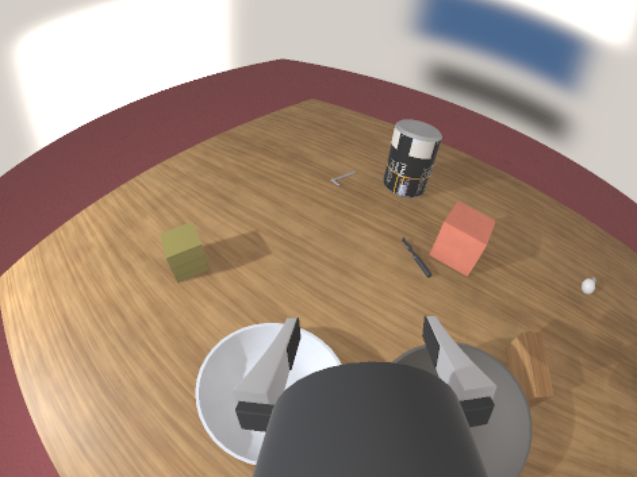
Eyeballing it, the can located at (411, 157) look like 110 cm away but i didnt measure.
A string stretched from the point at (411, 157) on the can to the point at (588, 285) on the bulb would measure 34.8 cm.
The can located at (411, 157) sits 40.2 cm from the camera.
